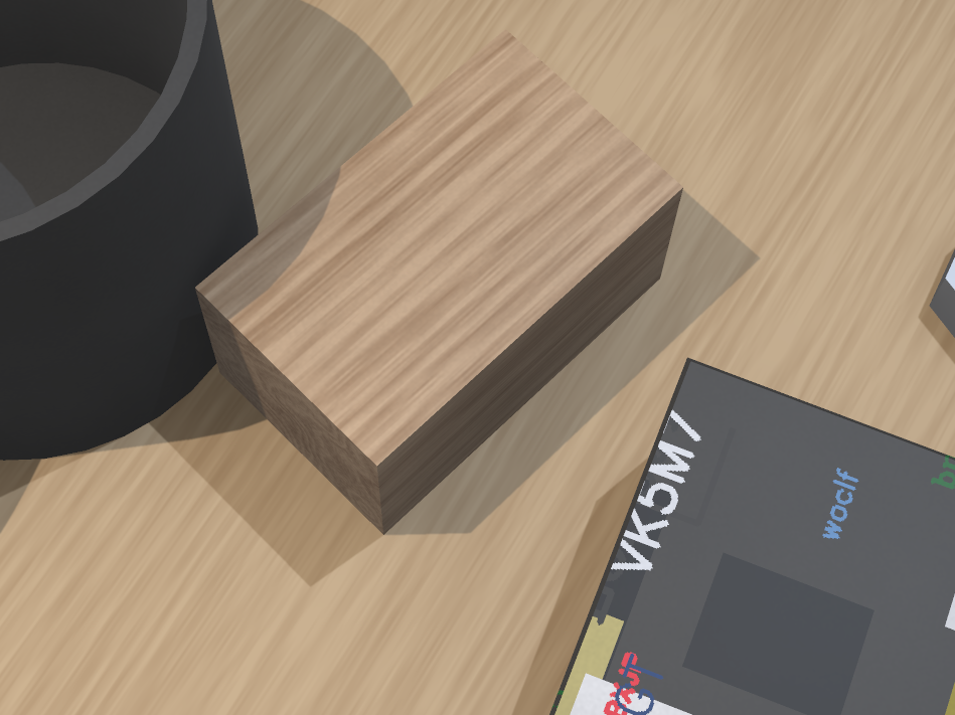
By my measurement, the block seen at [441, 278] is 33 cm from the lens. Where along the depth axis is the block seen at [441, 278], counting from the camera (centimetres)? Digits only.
33
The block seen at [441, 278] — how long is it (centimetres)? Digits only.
8.2
